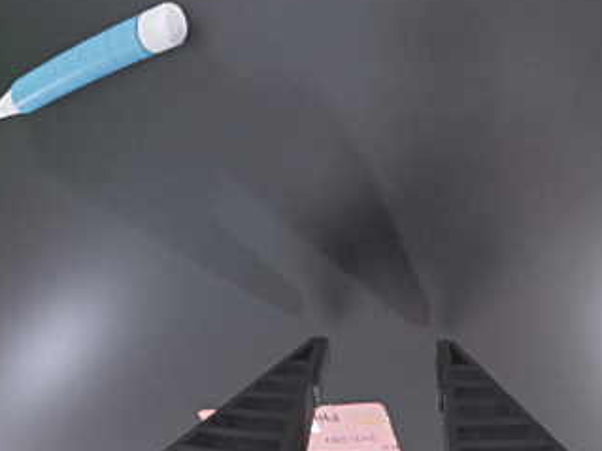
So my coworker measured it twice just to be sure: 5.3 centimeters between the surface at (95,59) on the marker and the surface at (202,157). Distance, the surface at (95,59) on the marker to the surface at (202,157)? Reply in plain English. The answer is 5.3 centimeters.
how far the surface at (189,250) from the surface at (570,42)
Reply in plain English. 15.4 centimeters
